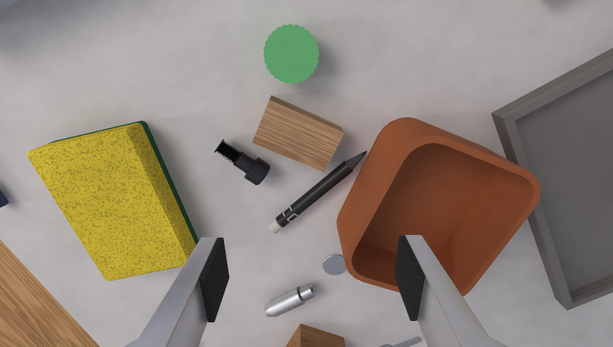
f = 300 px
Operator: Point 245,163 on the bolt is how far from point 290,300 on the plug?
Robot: around 13.5 centimetres
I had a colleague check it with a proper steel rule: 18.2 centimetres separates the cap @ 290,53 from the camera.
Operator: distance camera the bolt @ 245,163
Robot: around 21.7 centimetres
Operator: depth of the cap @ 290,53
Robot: 18.2 centimetres
